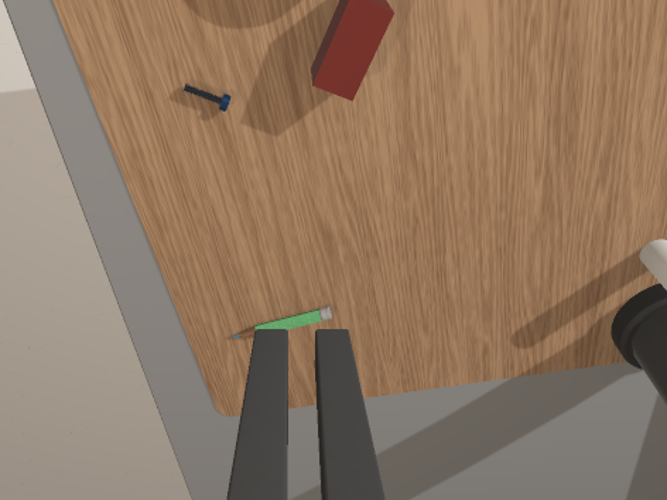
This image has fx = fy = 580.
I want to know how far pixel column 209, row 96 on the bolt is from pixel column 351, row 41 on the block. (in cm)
10.2cm.
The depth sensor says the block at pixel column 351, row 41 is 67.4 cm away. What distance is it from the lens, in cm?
67.4cm.
